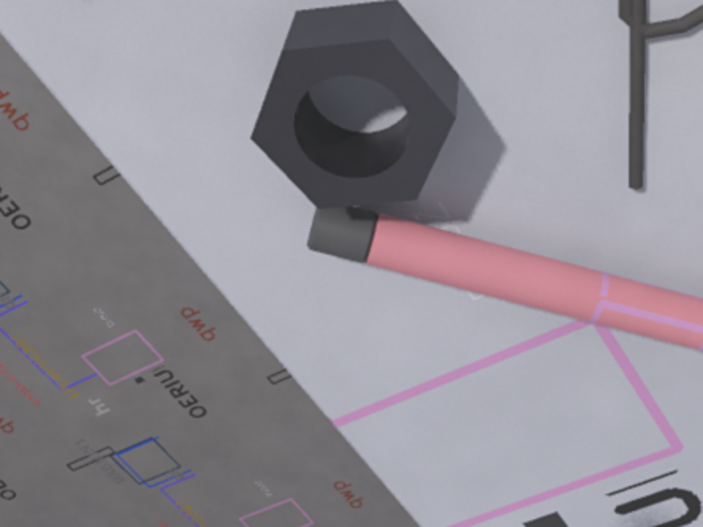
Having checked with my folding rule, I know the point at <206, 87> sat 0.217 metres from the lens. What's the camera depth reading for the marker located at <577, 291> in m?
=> 0.223 metres
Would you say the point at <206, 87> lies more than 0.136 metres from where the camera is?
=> yes
